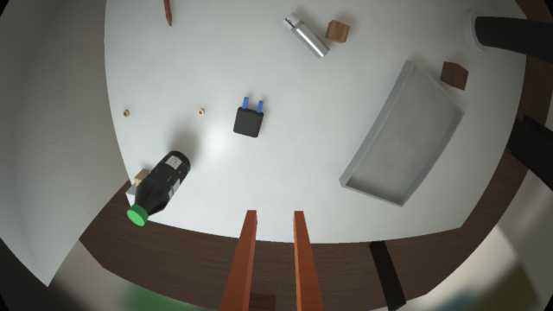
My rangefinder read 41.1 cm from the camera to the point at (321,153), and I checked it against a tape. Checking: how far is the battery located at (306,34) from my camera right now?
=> 27.4 cm.
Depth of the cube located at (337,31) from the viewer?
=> 26.4 cm.
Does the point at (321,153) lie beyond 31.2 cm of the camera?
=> Yep.
